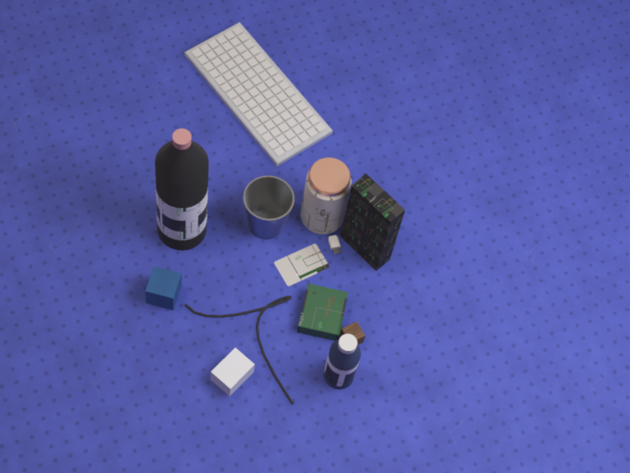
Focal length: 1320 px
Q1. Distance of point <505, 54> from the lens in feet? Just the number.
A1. 9

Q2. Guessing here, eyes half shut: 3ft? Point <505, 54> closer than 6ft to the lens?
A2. no

